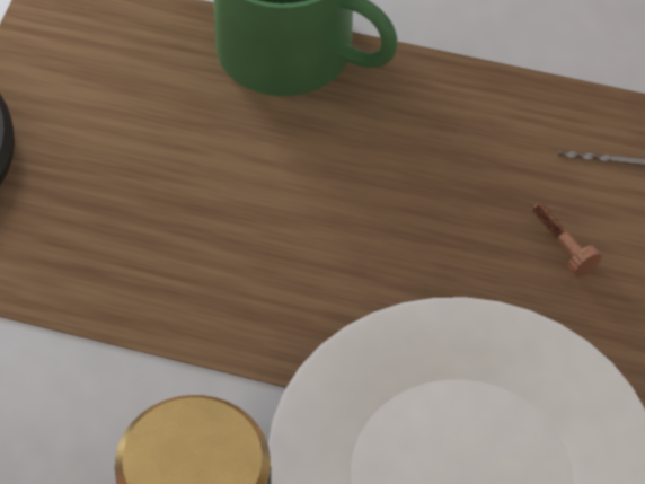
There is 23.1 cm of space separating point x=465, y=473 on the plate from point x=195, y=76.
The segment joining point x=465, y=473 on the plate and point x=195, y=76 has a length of 23.1 cm.
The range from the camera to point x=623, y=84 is 84.6 cm.
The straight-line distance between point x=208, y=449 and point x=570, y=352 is 17.5 cm.
